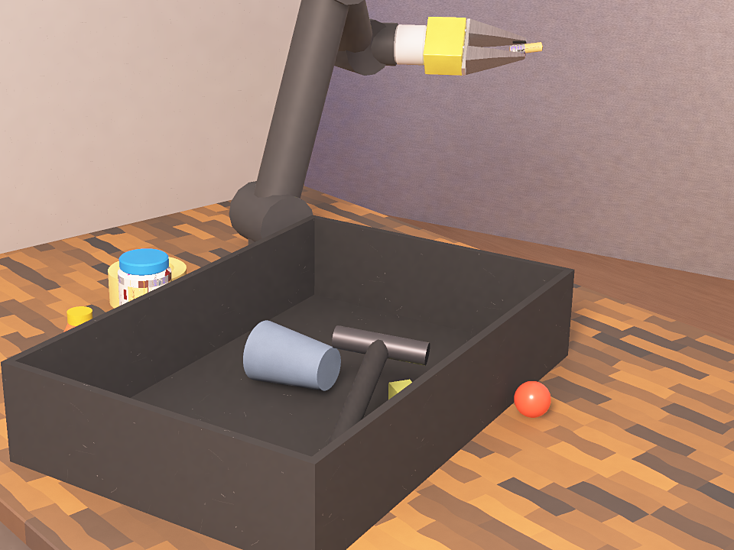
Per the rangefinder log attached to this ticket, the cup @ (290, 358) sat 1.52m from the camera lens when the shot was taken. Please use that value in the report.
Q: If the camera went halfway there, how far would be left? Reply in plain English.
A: That comes to 0.76m.
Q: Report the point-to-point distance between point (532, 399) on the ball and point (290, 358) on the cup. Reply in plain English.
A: It comes to 0.29m.
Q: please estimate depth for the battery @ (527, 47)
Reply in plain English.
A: The depth is 2.02m.
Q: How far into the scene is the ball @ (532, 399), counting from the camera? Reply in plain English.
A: That's 1.49m.
